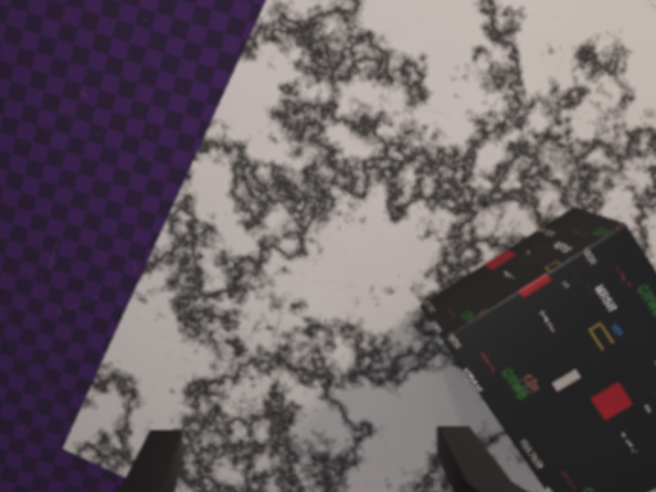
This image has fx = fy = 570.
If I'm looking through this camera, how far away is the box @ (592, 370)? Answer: About 29.6 centimeters from the camera.
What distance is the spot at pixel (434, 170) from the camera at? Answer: The spot at pixel (434, 170) sits about 31.8 centimeters away.
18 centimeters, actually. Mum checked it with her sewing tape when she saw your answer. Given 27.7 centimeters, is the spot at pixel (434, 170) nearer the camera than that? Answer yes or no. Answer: Yes.
